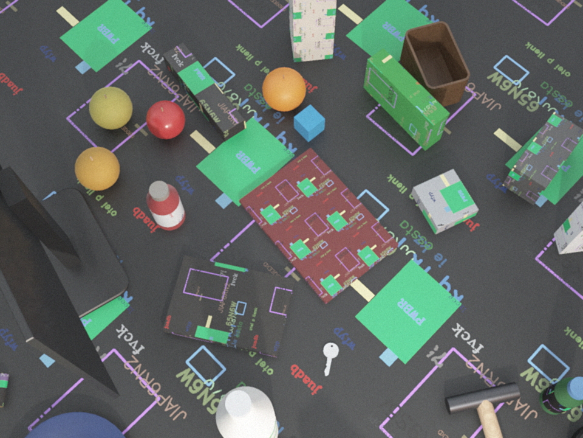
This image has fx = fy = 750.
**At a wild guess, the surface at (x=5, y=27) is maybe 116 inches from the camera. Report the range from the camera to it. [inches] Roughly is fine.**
56 inches.

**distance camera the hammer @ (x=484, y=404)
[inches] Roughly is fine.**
45 inches.

